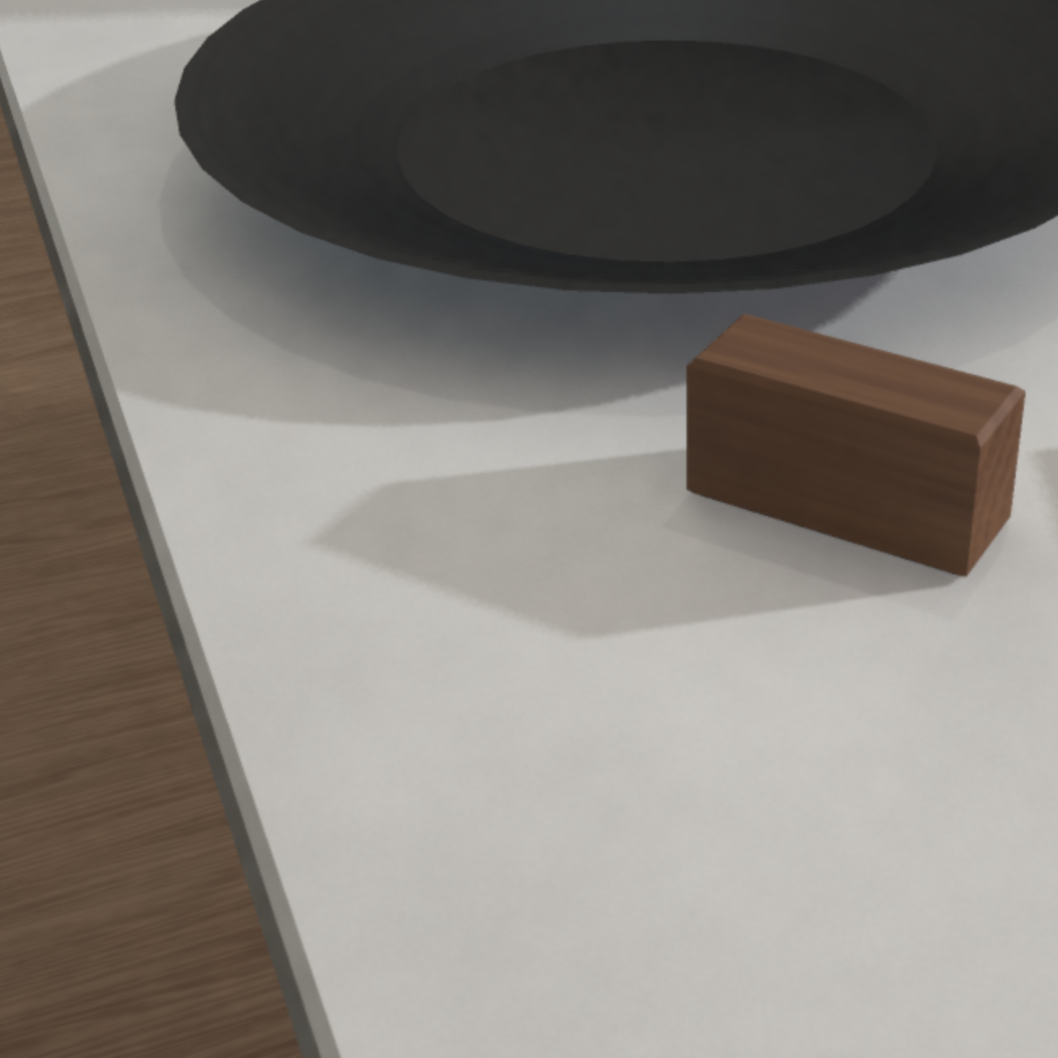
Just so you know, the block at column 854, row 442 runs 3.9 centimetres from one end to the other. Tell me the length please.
3.9 centimetres

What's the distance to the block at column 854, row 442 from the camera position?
about 21 centimetres

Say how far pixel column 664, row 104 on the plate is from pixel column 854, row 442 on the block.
about 12.6 centimetres

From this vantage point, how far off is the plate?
about 31.6 centimetres

